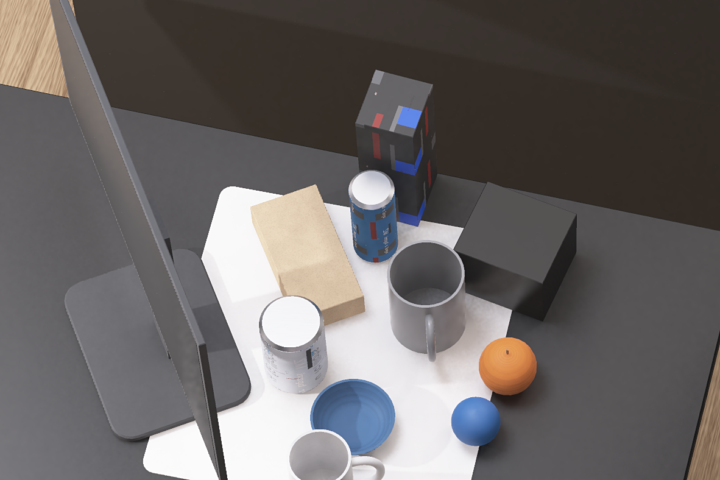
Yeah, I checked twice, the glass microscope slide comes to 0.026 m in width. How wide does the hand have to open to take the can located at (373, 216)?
Somewhere near 0.05 m.
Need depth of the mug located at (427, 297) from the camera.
4.56 m or so.
